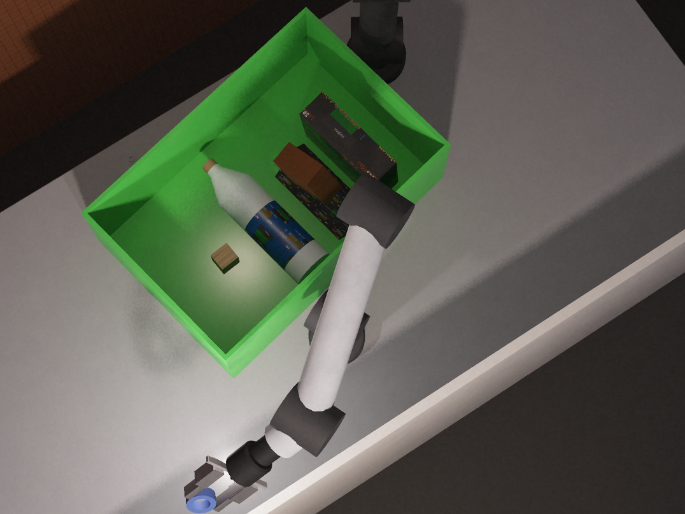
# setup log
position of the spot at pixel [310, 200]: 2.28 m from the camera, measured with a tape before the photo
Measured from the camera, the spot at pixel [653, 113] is 2.35 m away.
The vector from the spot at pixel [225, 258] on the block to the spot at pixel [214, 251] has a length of 0.04 m.
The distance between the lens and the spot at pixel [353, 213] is 1.77 m.
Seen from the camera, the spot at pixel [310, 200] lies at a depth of 2.28 m.
